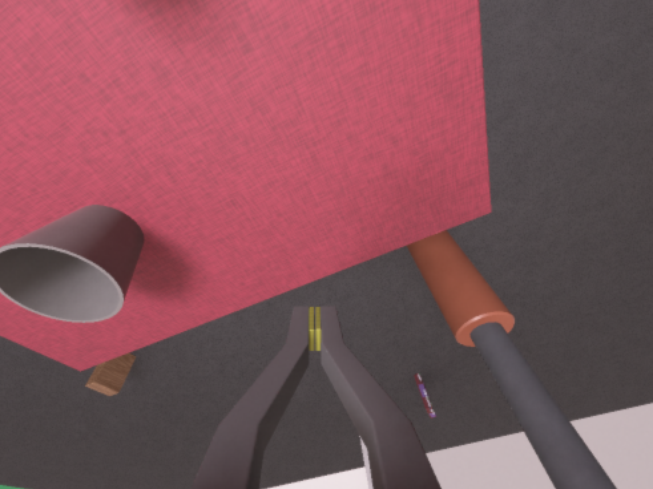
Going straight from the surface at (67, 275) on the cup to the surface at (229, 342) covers 1.476 metres.
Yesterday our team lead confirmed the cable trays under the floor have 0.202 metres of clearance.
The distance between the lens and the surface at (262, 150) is 0.244 metres.
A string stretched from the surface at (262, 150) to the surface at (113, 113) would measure 0.117 metres.
